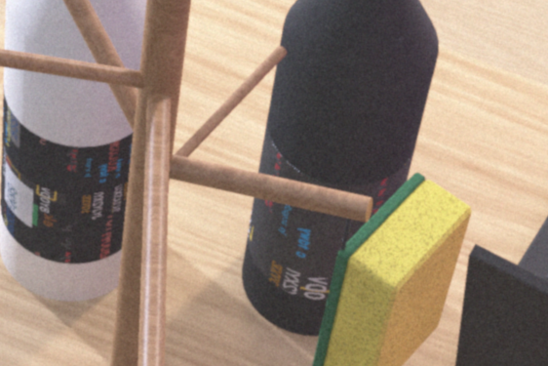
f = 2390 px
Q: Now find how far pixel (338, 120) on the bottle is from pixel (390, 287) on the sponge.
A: 0.204 m
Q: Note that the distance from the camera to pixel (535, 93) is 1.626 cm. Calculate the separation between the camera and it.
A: 1.626 cm can't be right. It looks like about 1.626 m.
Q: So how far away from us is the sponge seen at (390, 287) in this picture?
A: 1.132 m
